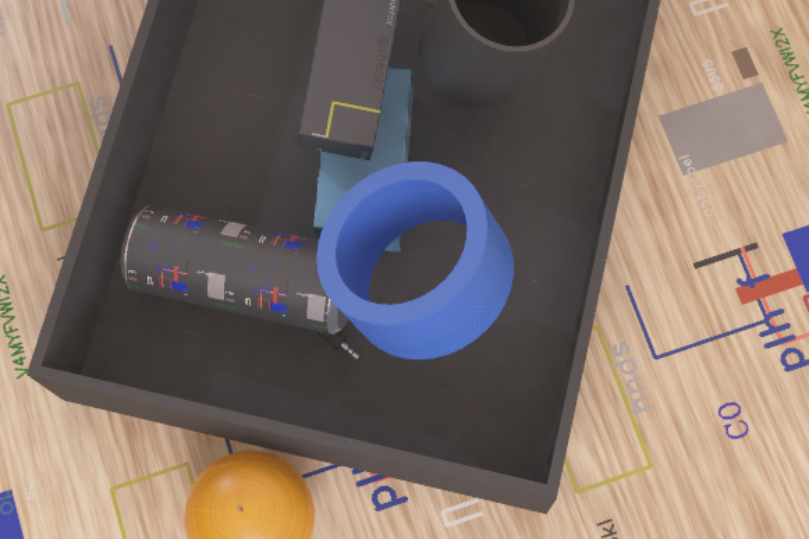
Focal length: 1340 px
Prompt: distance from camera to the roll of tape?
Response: roughly 768mm

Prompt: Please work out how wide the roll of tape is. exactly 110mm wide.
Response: 110mm

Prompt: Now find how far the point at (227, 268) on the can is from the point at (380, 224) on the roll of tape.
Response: roughly 93mm

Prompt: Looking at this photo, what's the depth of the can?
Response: roughly 784mm

